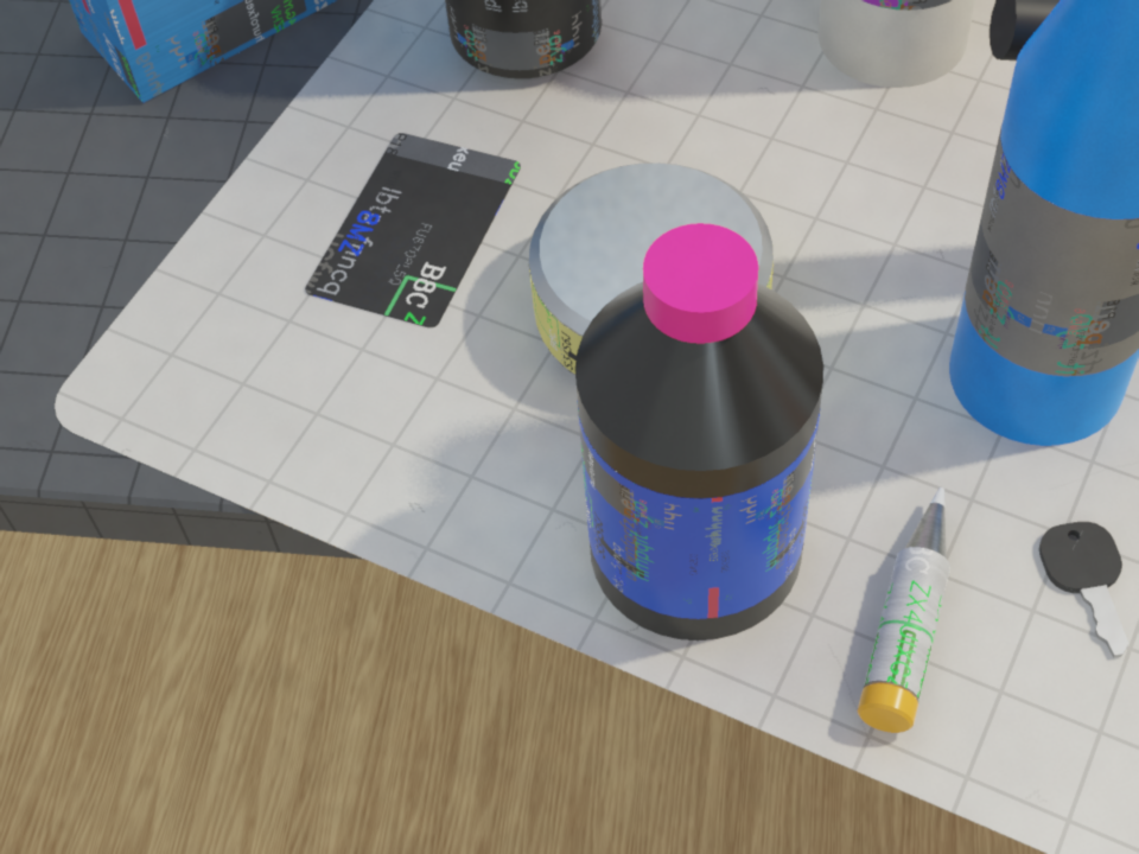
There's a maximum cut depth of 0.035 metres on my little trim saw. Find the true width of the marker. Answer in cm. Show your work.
Distance ≈ 52.2 cm
Endpoints: (885, 602), (938, 616)
Size in pixels = sqrt((938 - 885)^2 + (616 - 602)^2) = 55 px
Focal length ≈ 1690 px
True size = distance * size in pixels / focal length = 52.2 * 55 / 1690 = 1.7 cm
